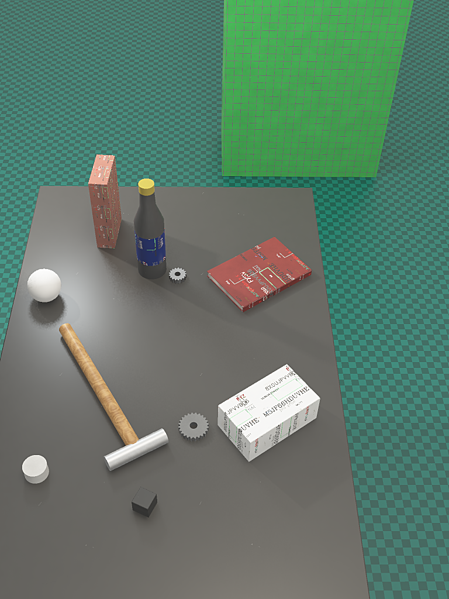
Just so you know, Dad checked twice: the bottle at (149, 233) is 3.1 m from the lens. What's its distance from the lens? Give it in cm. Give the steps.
Distance from the camera: about 310.0 cm (from the question)
There's nothing to calculate: the depth is 310.0 cm.
